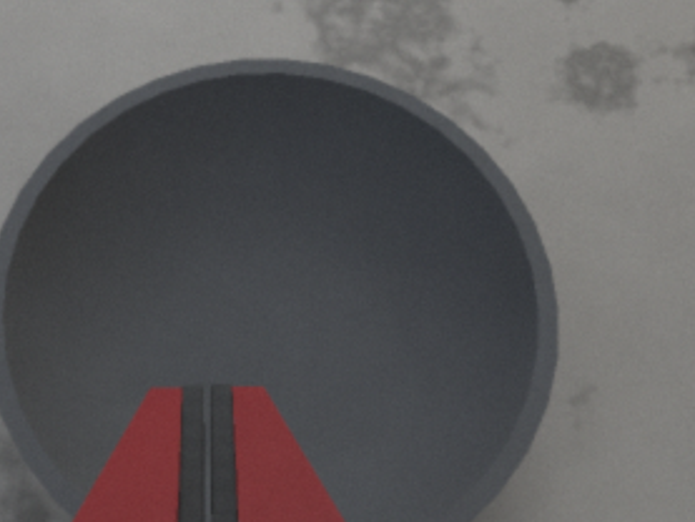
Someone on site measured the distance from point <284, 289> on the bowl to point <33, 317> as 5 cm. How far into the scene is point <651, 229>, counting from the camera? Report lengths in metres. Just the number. 0.209
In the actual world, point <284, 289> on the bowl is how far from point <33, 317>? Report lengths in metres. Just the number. 0.05
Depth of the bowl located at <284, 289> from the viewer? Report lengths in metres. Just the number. 0.189
